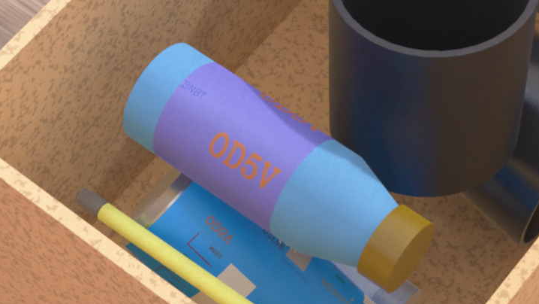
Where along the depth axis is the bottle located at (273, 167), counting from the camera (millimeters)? About 559 millimeters.
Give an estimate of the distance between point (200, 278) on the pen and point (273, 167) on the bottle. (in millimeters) 56 millimeters or so.
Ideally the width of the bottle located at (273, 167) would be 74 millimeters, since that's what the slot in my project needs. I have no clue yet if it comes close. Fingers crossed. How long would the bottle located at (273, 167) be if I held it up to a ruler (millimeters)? Roughly 124 millimeters at its longest.
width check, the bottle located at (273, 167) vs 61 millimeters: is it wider No.
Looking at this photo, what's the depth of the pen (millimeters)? It's roughly 588 millimeters from the lens.
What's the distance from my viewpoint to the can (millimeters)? About 611 millimeters from the camera.
